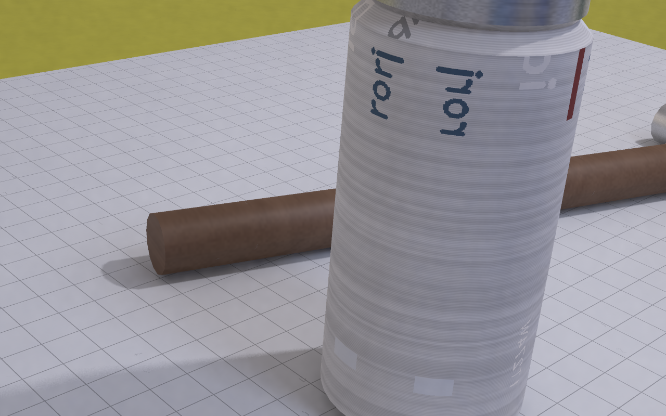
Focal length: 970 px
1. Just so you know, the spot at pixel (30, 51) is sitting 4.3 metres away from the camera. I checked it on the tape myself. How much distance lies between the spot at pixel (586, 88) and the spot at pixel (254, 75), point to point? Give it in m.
0.301 metres
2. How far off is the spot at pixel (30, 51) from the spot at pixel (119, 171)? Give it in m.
3.915 metres
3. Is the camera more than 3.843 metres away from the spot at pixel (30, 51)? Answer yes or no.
yes
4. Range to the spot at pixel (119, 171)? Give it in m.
0.633 metres
